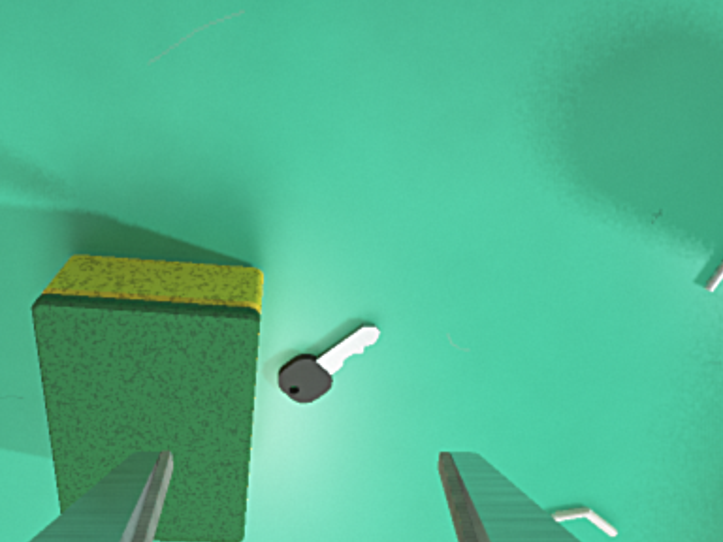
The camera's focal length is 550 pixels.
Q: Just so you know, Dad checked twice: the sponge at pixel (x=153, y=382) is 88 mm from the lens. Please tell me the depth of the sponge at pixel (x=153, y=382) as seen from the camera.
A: 88 mm
